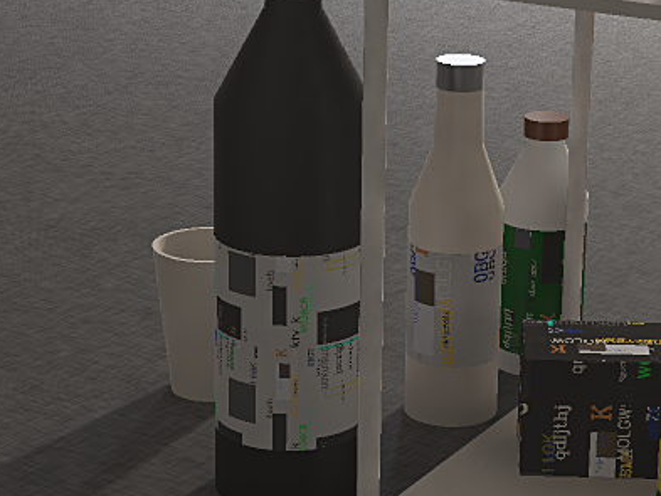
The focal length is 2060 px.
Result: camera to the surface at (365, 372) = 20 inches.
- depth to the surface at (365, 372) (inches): 20
